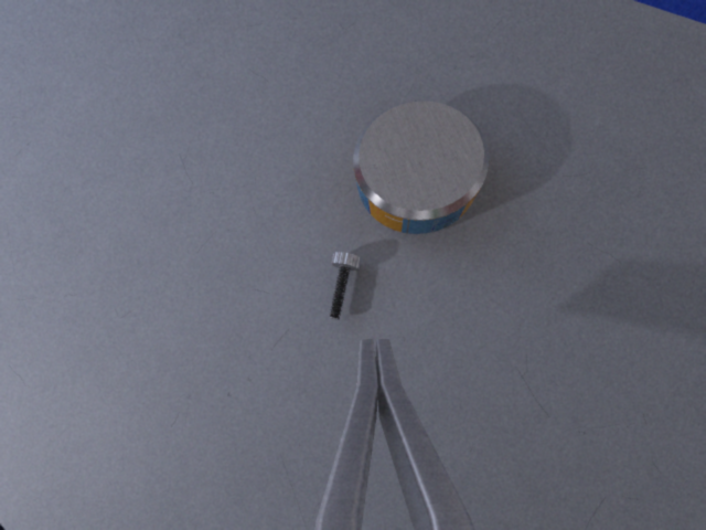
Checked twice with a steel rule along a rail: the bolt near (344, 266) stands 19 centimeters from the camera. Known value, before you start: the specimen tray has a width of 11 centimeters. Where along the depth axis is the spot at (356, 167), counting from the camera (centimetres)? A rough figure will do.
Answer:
18 centimeters
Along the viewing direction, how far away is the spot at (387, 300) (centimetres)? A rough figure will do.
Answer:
19 centimeters
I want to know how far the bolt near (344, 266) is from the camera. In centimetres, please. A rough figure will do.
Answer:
19 centimeters
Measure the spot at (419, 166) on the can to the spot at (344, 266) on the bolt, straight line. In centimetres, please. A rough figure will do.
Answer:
7 centimeters
